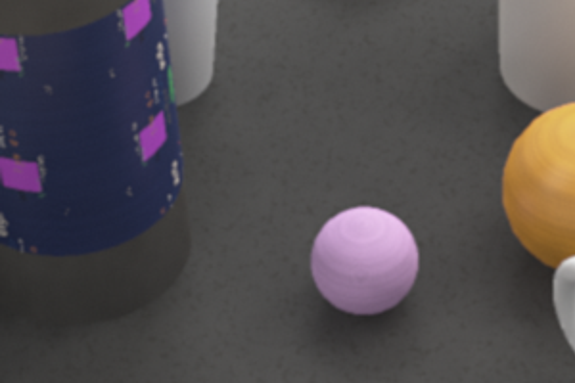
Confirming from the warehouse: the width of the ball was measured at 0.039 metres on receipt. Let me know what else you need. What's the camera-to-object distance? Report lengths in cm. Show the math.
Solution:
Actual span ≈ 3.9 cm (from the question)
Edges: (311, 261), (416, 261)
Span in pixels = 416 - 311 = 105 px
Focal length ≈ 2680 px
Distance from the camera = focal length · actual span / span in pixels = 2680 · 3.9 / 105 = 99.5 cm
